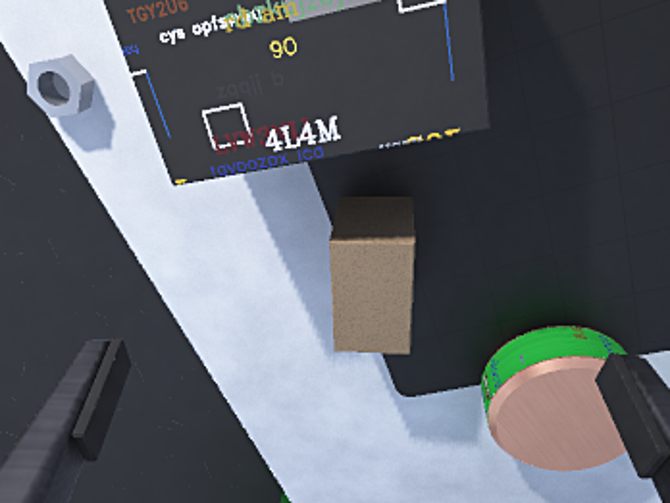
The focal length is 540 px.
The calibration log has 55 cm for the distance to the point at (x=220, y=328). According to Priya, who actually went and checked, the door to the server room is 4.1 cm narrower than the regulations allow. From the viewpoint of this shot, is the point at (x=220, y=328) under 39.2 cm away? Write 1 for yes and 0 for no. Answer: 0
